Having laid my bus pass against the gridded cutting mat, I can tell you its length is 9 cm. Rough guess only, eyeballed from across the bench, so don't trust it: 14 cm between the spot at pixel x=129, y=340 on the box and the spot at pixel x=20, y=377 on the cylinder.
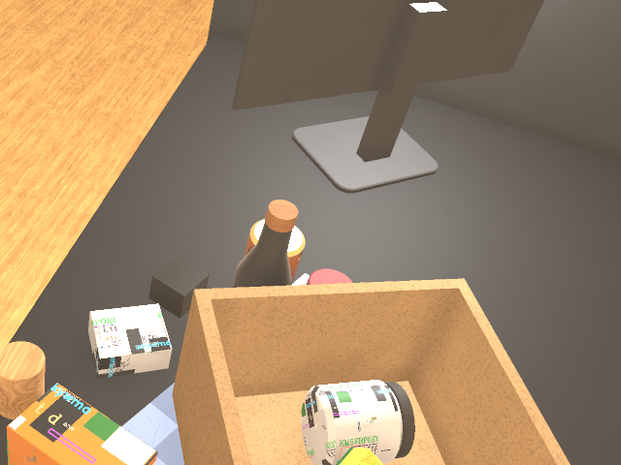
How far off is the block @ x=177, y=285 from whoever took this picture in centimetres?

approximately 88 cm

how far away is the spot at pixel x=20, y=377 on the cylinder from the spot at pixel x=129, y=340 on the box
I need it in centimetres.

approximately 13 cm

